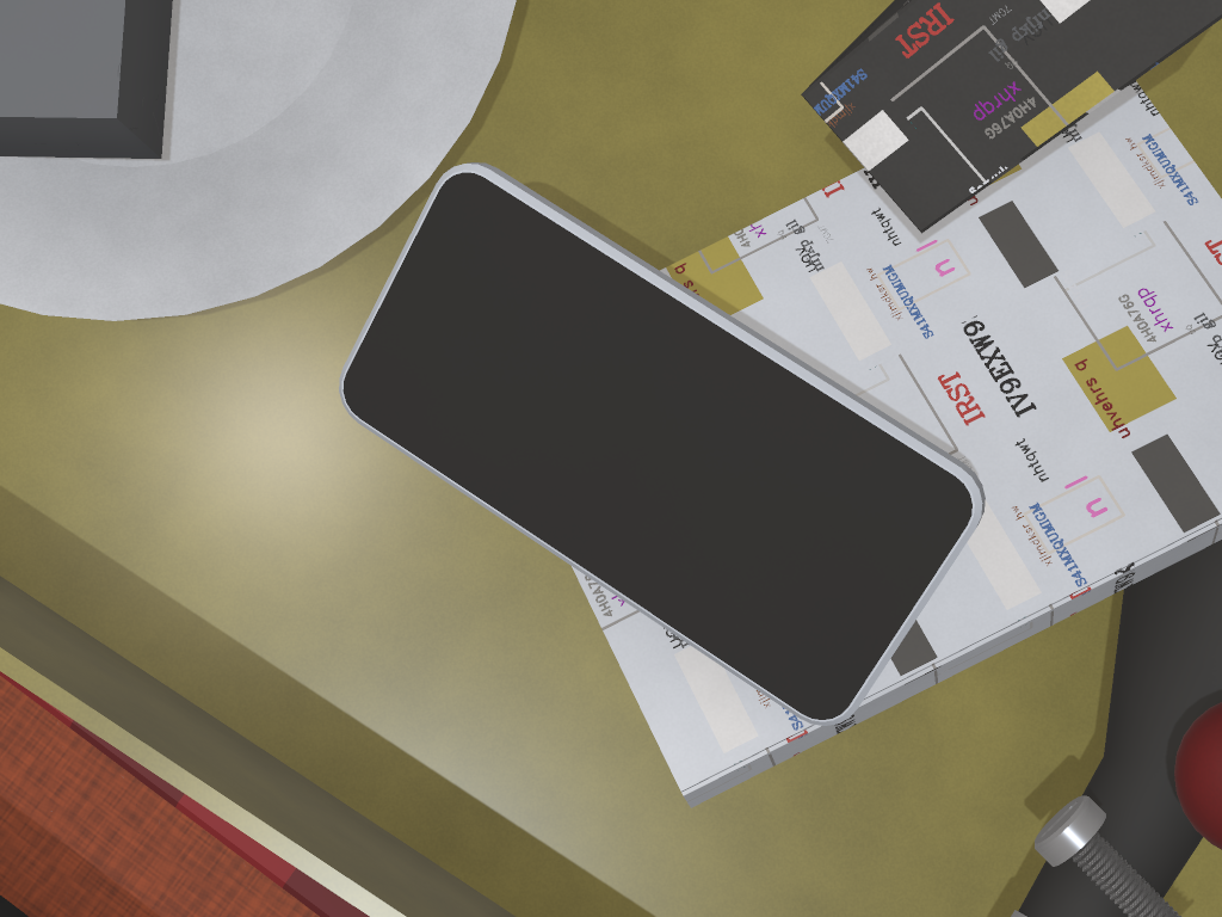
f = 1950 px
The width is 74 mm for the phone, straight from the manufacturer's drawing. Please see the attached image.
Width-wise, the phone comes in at 74 mm.
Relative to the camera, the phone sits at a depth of 466 mm.
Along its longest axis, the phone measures 152 mm.
